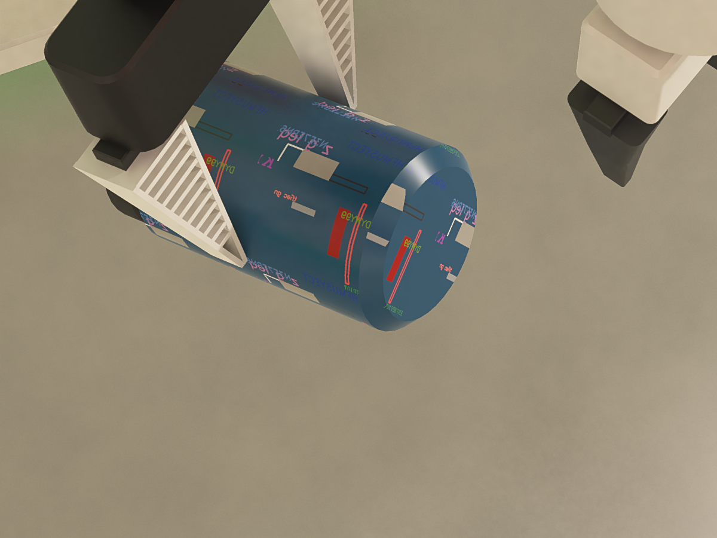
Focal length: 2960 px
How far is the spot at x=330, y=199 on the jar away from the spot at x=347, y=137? 0.026 m
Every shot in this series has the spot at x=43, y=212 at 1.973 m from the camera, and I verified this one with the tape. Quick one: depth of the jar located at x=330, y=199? 1.021 m
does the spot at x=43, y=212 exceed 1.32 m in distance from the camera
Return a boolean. true
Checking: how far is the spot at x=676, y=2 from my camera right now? 0.836 m
